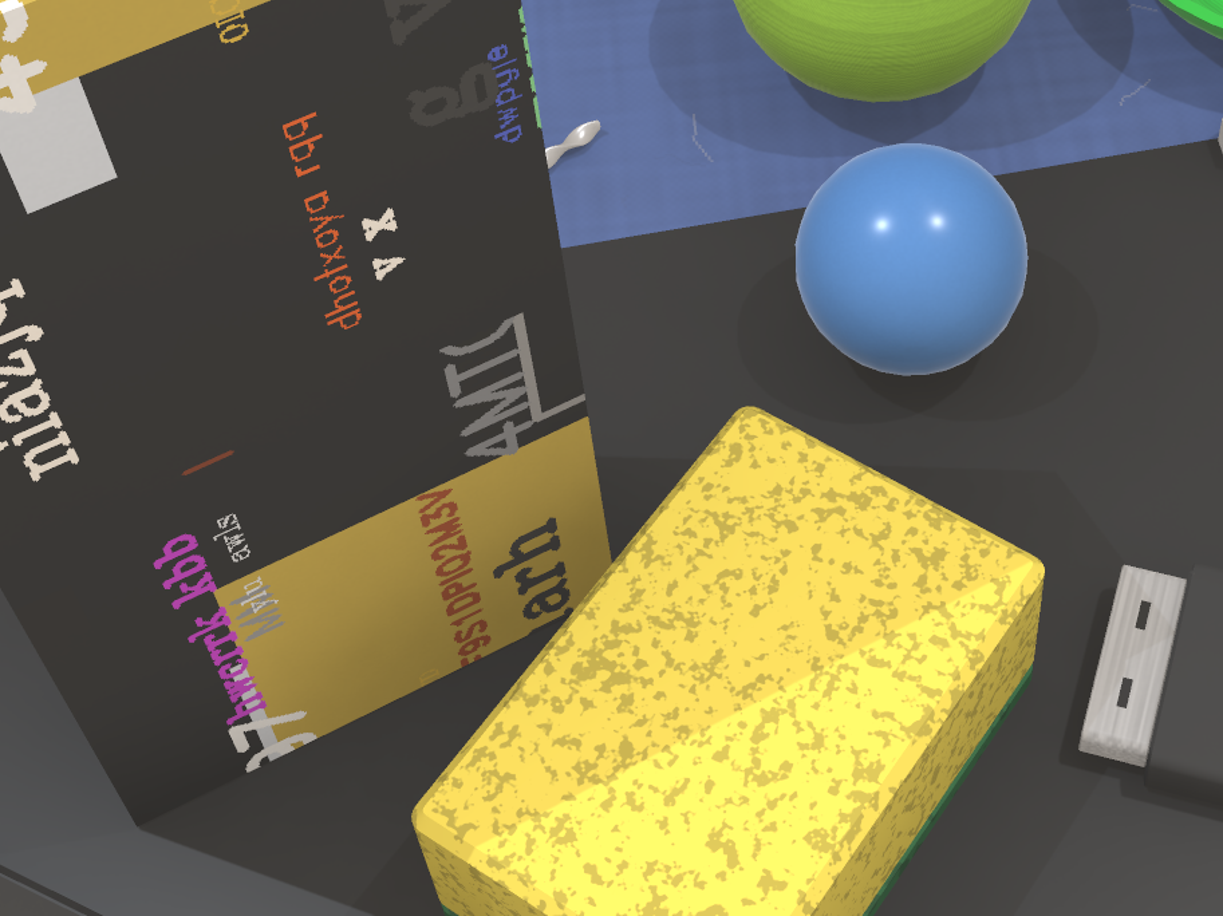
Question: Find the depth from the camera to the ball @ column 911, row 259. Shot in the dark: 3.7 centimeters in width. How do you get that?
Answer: Actual size ≈ 4.1 cm
Opposite edges: (796, 259), (1026, 259)
Size in pixels = 1026 − 796 = 230 px
Focal length ≈ 2360 px
Depth = focal length × actual size ÷ size in pixels = 2360 × 4.1 ÷ 230 = 42.1 cm
